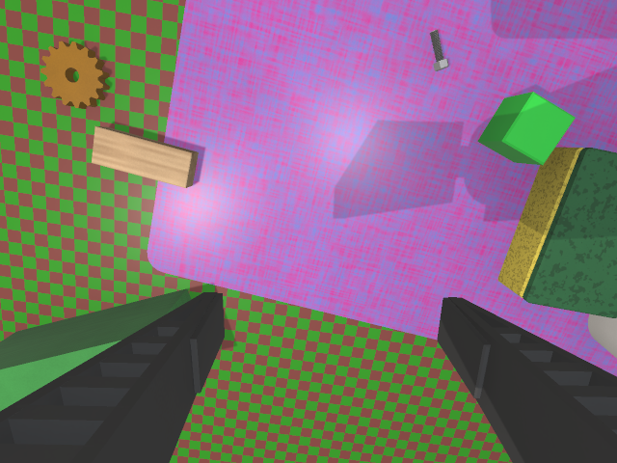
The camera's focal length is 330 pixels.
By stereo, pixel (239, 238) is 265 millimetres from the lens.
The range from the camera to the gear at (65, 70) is 225 millimetres.
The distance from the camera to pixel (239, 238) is 265 millimetres.
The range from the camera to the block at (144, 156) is 232 millimetres.
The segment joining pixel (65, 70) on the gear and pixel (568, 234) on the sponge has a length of 362 millimetres.
